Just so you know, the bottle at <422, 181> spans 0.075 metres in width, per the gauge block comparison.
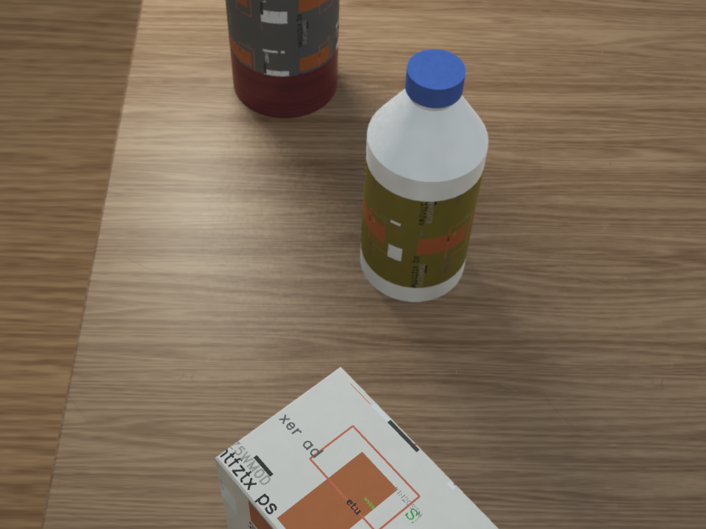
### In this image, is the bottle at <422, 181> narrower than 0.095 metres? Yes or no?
Yes

